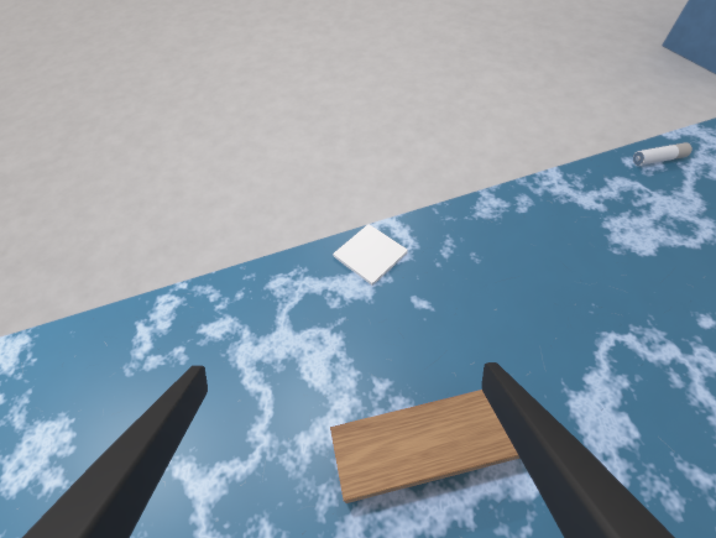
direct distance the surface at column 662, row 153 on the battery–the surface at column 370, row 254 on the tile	311mm
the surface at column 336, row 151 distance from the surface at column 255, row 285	1263mm
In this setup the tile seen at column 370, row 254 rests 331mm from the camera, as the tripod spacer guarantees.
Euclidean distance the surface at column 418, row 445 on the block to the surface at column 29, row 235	1646mm
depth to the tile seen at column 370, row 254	331mm
